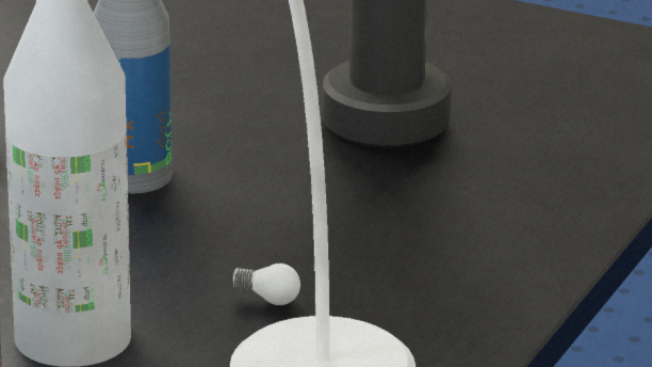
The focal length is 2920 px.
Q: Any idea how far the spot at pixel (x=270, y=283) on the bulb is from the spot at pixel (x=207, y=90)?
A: 0.35 m
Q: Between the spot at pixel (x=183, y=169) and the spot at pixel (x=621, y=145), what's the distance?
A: 0.32 m
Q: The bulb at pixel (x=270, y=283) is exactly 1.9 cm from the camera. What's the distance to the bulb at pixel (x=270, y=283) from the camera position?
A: That 1.9 cm doesn't fit this picture. I'd estimate 1.93 m.
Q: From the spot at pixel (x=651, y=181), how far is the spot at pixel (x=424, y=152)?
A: 0.17 m
